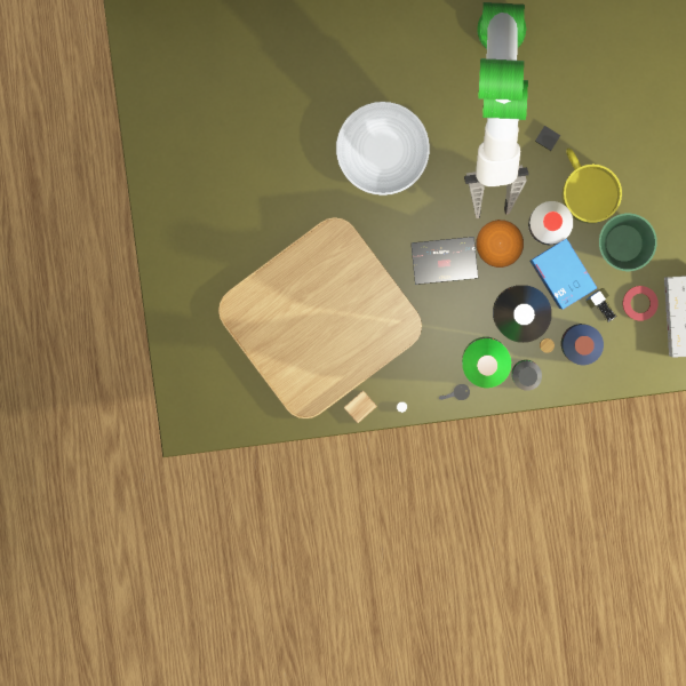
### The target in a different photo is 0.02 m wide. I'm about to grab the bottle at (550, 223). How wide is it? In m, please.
~0.07 m.

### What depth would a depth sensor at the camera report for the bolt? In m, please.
~4.5 m.

